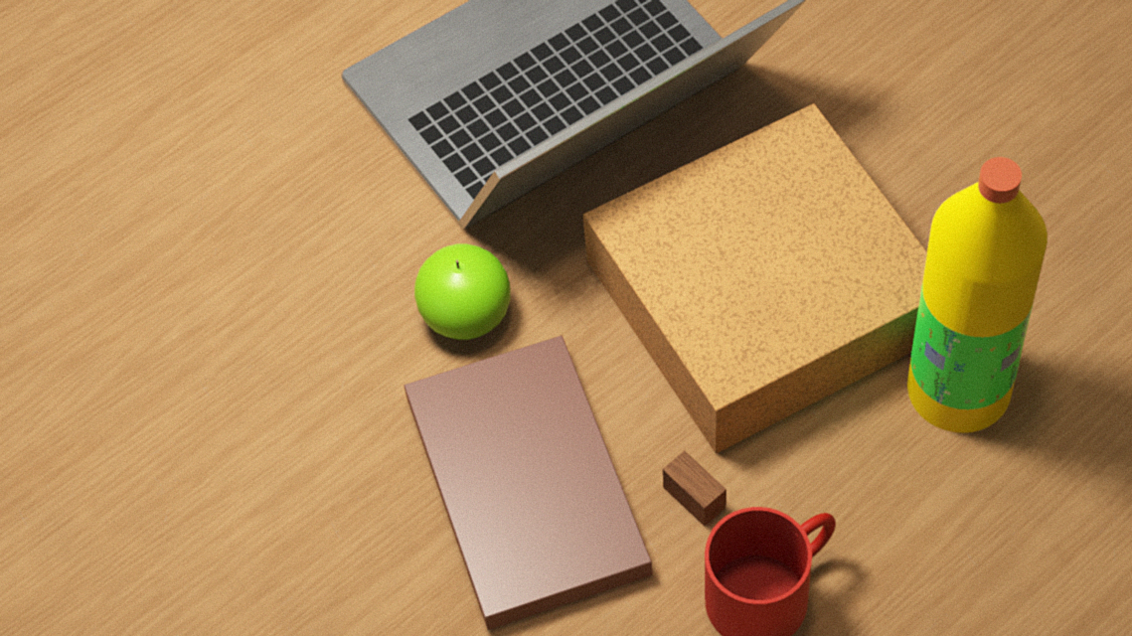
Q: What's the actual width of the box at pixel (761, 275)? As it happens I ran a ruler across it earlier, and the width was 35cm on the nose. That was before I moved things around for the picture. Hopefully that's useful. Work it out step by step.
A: Physical span = 35.0 cm (your figure)
So the width is 35.0 cm.
